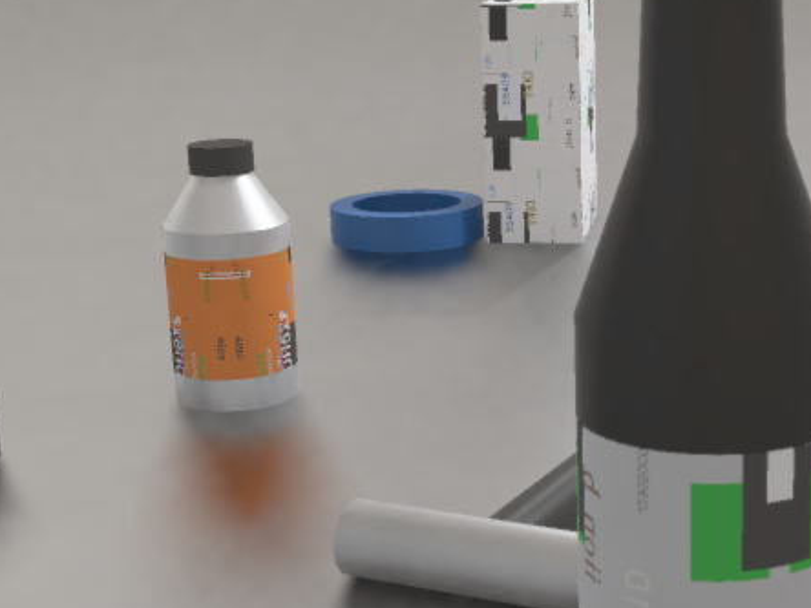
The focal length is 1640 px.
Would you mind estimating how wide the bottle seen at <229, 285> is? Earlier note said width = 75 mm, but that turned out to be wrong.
I'd put it at 56 mm.
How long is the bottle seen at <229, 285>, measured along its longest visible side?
Approximately 125 mm.
